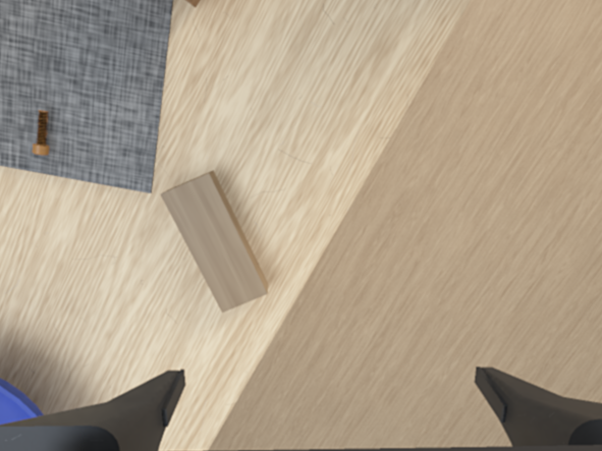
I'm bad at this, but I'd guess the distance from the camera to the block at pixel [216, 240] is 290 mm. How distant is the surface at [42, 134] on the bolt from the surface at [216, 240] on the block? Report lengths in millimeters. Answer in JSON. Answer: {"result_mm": 109}
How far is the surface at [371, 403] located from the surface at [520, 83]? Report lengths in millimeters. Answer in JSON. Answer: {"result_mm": 1045}
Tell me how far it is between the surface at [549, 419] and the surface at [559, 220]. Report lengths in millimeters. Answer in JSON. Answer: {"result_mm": 1330}
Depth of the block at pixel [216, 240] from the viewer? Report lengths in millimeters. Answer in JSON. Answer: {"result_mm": 243}
